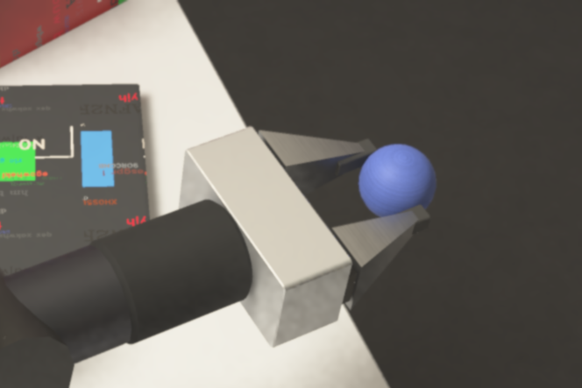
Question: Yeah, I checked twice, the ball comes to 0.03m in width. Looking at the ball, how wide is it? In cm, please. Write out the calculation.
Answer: Actual span = 3.0 cm, as given
Answer: 3.0 cm
